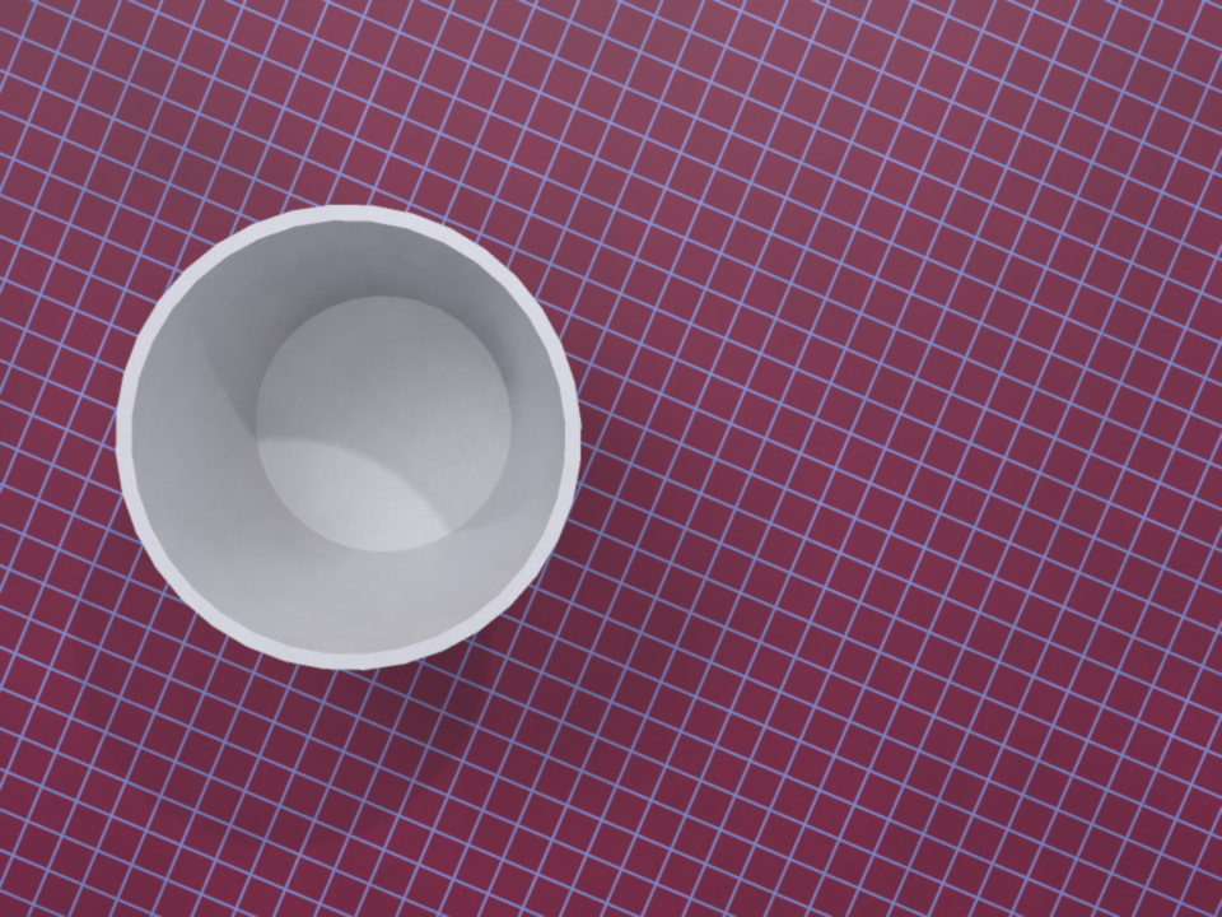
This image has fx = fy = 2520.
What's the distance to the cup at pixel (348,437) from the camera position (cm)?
56 cm
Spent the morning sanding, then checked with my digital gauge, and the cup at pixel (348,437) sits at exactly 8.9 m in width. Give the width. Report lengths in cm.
I think there's been a mix-up: it looks like 8.9 cm, not 8.9 m.
